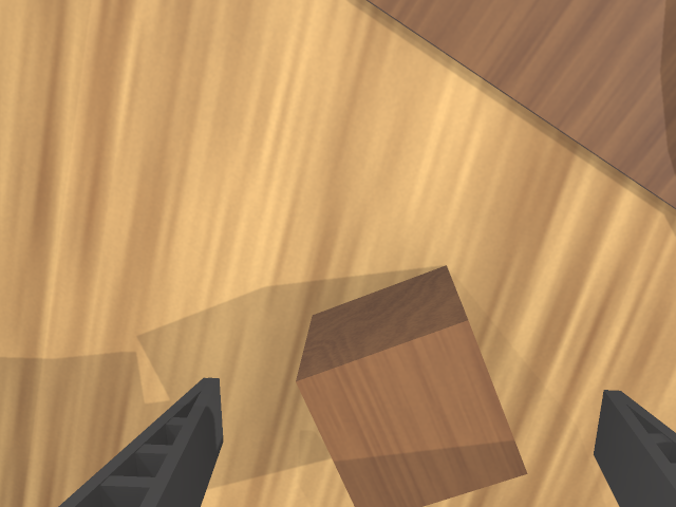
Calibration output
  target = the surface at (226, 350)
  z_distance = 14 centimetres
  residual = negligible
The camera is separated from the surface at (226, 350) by 14 centimetres.
